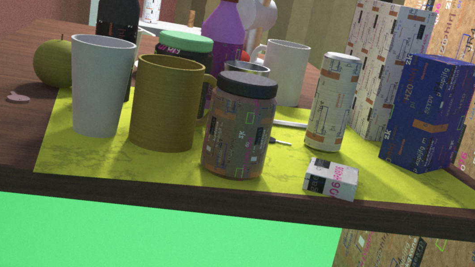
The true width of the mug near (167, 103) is 7.8cm.
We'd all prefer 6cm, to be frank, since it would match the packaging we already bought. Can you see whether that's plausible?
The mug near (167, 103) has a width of 7.8cm.
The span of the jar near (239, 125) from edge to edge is 7.1cm.
